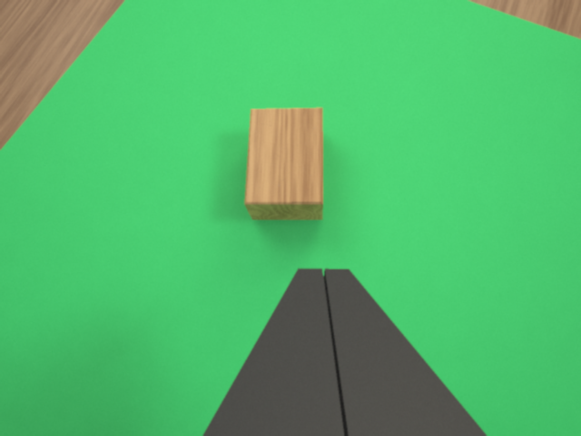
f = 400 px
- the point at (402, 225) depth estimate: 23.3 cm.
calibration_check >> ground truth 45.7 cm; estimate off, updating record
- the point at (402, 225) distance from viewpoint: 45.7 cm.
